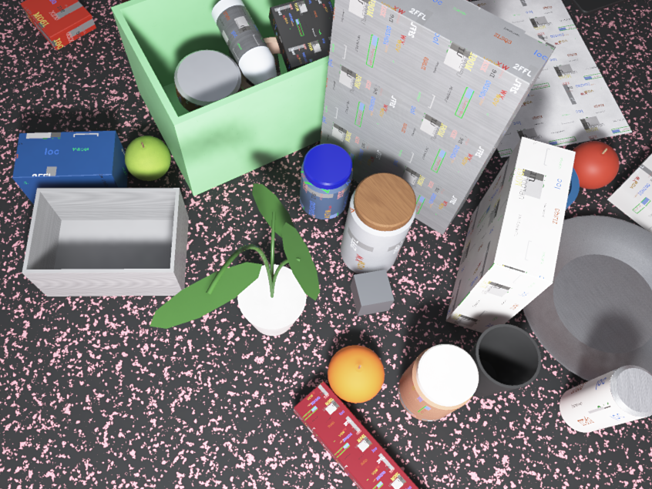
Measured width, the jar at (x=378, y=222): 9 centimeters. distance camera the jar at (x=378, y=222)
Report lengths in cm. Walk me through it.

Real size = 9.0 cm (as stated)
Edge pixels: (346, 217), (407, 231)
Size in the image = sqrt((407 - 346)^2 + (231 - 217)^2) = 63 px
Focal length: about 610 px
Depth = focal length * real size / size in the image = 610 * 9.0 / 63 = 87.1 cm
